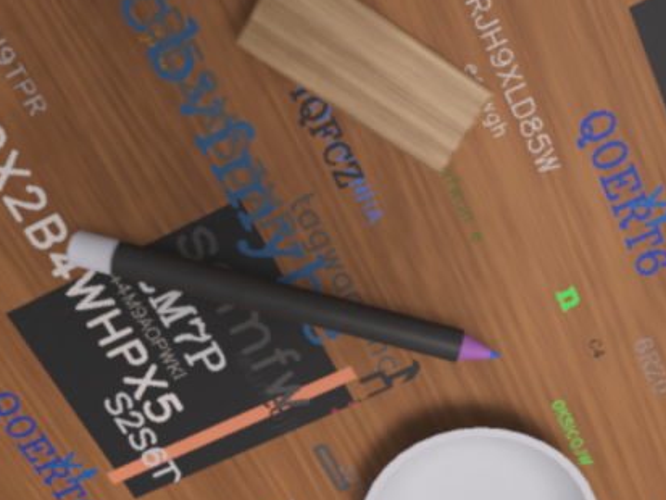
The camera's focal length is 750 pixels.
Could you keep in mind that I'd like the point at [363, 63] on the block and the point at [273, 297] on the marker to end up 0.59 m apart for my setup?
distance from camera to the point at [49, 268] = 0.275 m
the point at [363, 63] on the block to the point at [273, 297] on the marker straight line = 0.085 m
